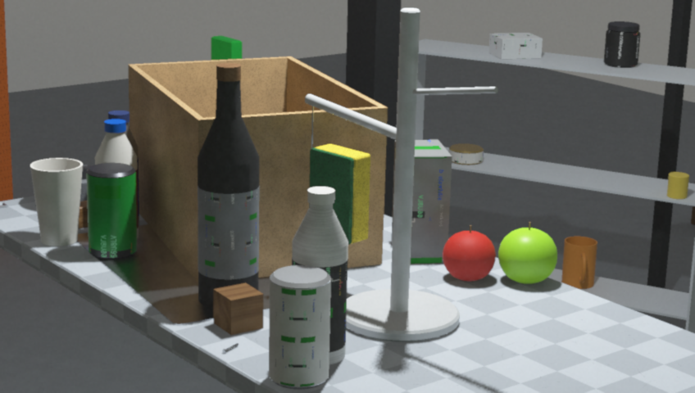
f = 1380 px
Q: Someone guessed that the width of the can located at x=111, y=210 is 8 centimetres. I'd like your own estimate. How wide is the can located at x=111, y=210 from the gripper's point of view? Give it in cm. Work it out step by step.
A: Distance from the camera ≈ 186.9 cm
Endpoints: (88, 211), (135, 210)
Apparent size = √((135 − 88)² + (211 − 210)²) = 47 px
Real size = distance from the camera × apparent size ÷ focal length = 186.9 × 47 ÷ 1380 = 6.4 cm
